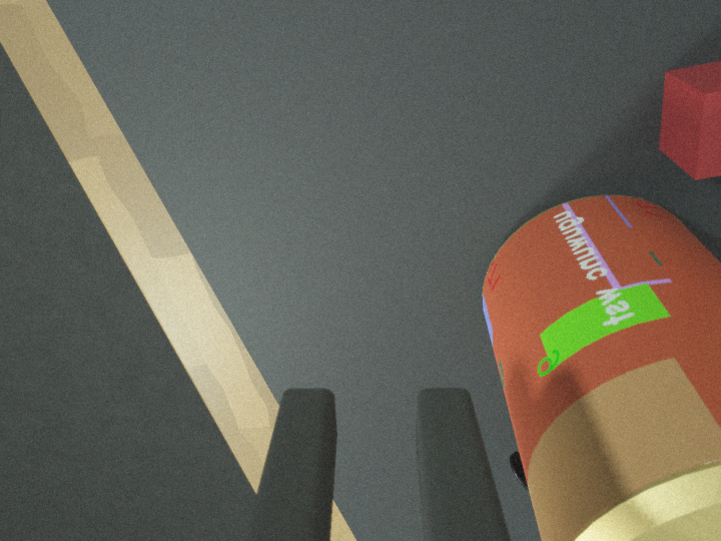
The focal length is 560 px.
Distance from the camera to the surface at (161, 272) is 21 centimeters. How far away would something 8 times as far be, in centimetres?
168
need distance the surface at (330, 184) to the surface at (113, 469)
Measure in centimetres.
178.9
